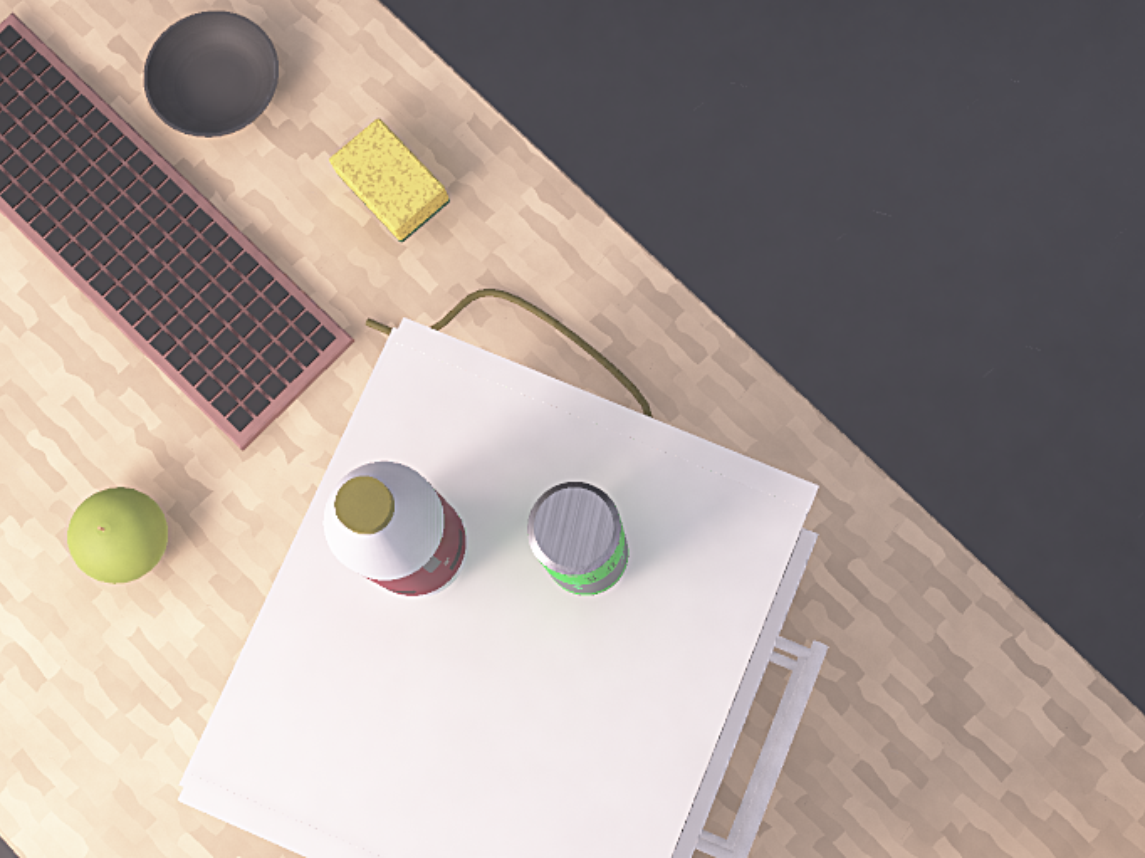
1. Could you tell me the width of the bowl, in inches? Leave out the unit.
5
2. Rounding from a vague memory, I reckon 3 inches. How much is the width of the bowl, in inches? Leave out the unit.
5
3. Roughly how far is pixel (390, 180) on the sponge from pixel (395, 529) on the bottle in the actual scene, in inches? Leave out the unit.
23
